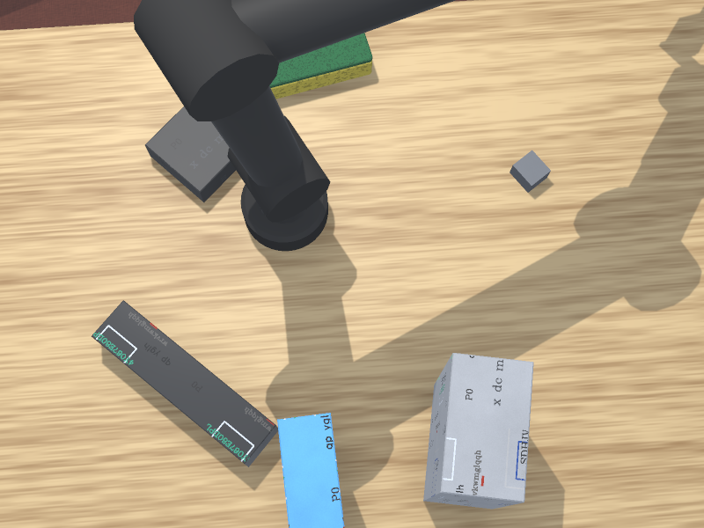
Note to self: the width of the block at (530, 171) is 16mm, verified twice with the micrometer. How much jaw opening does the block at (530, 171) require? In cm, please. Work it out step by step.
Actual span = 1.6 cm (as stated)
There's nothing to calculate: the width is 1.6 cm.
